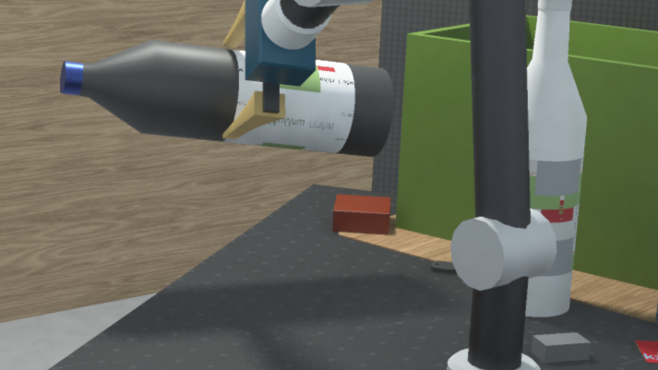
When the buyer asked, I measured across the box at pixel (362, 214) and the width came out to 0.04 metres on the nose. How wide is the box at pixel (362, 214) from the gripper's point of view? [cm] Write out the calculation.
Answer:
Actual size = 4.0 cm (from the question)
Answer: 4.0 cm
